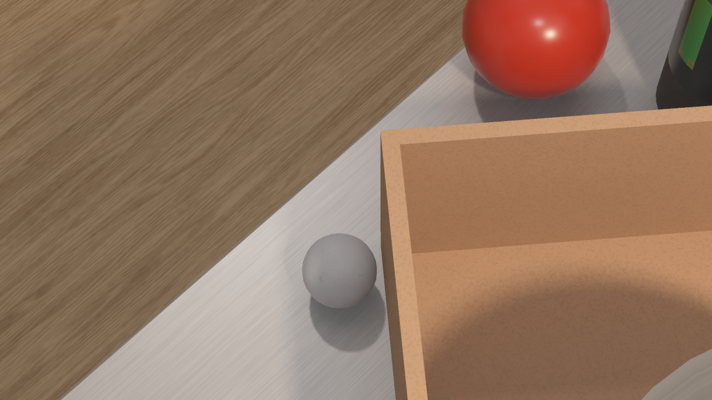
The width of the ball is 39 millimetres.
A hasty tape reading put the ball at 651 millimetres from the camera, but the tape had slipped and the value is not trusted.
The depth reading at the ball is 703 millimetres.
